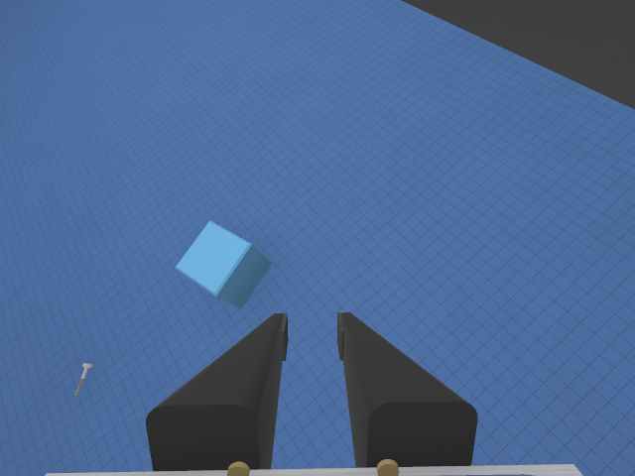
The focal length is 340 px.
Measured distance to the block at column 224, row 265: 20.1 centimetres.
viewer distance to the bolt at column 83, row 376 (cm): 23.1
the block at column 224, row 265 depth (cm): 20.1
